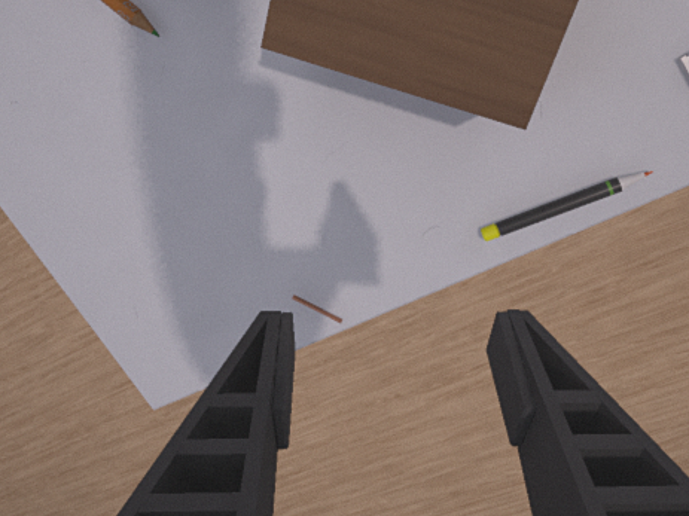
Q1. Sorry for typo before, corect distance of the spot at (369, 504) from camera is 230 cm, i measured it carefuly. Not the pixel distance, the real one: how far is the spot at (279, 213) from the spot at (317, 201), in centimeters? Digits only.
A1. 3.5

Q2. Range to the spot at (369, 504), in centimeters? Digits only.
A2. 230

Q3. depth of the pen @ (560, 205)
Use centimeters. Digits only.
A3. 40.4

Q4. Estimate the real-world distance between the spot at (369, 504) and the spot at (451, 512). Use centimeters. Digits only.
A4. 33.4

